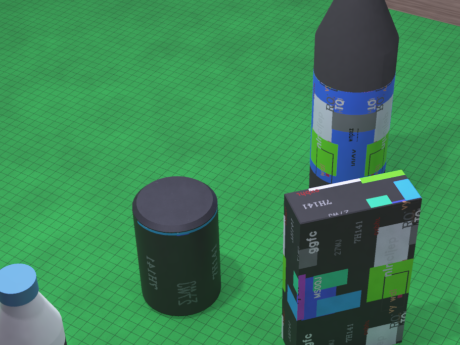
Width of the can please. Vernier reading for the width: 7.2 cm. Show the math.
True size ≈ 7.2 cm (your figure)
No estimate is needed, so the answer is 7.2 cm.
